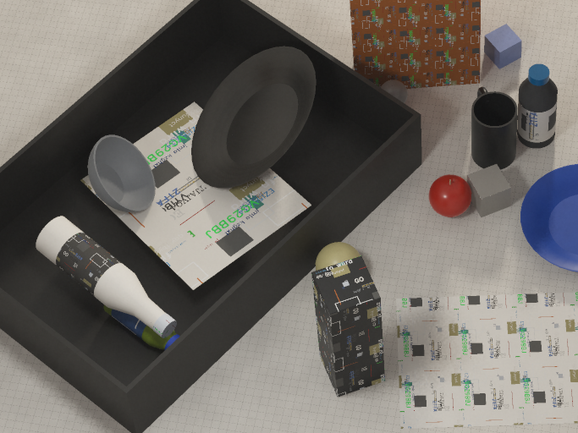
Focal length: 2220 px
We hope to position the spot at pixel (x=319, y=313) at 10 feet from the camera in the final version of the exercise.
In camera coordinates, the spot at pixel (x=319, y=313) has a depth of 9.7 feet.
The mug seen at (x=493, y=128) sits 10.4 feet from the camera.
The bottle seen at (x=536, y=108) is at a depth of 10.5 feet.
